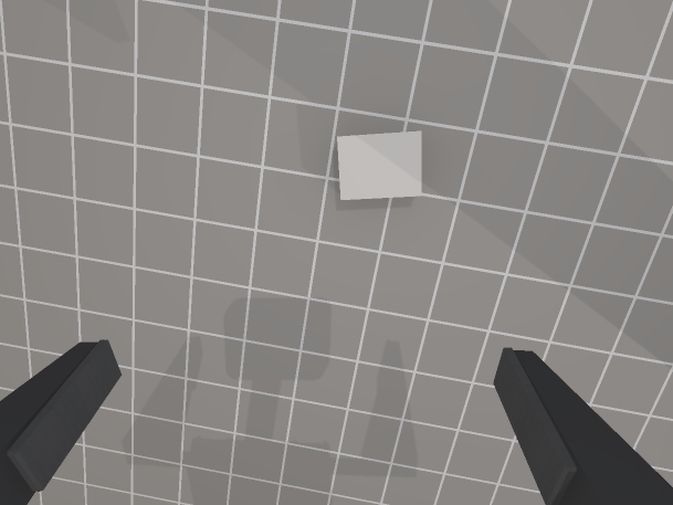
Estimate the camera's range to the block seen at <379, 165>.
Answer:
About 16.8 centimetres.
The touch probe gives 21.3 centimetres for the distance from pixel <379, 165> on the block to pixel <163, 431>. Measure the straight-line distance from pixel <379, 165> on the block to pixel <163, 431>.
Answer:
21.3 centimetres.
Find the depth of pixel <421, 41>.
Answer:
About 16.6 centimetres.
